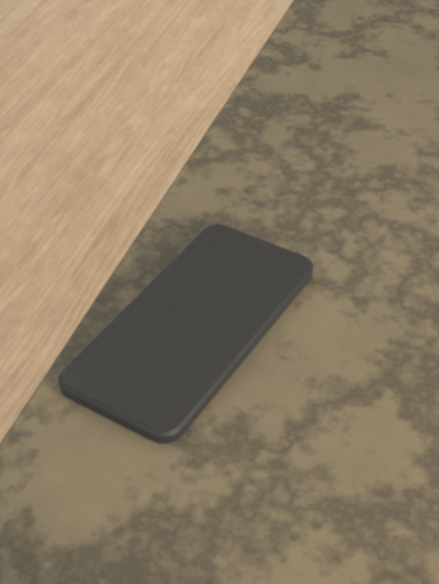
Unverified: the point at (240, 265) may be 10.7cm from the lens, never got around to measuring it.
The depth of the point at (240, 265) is 49.9cm.
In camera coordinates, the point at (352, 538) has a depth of 38.7cm.
